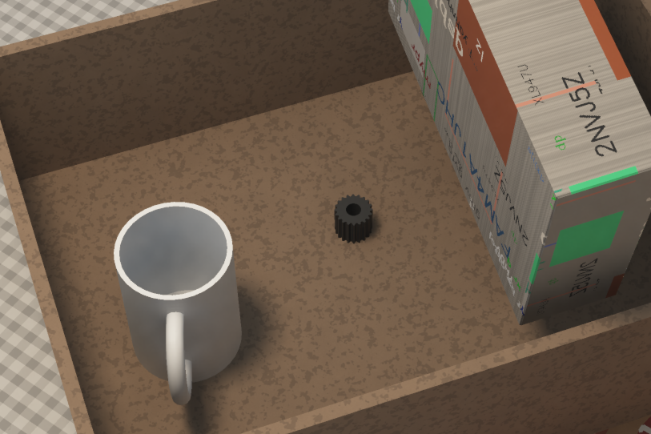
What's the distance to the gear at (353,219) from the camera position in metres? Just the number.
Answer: 0.956
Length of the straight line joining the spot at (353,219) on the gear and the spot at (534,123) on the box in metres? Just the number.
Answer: 0.25
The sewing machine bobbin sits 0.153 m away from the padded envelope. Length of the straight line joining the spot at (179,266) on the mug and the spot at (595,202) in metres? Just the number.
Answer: 0.294
